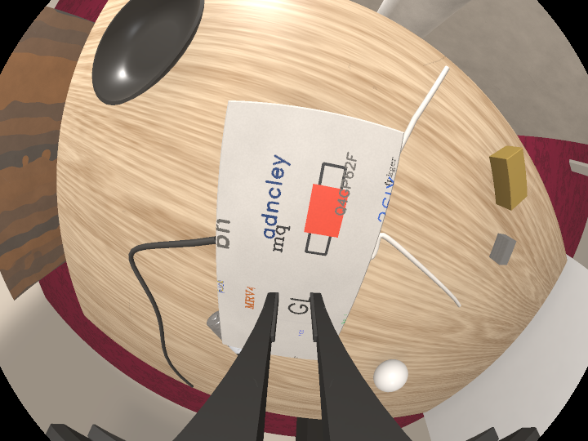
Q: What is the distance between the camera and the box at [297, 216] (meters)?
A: Depth: 0.087 meters.
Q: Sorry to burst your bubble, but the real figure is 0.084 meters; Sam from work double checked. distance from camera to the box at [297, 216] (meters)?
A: Depth: 0.084 meters.
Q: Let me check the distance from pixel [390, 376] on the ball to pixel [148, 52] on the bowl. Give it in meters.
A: 0.371 meters
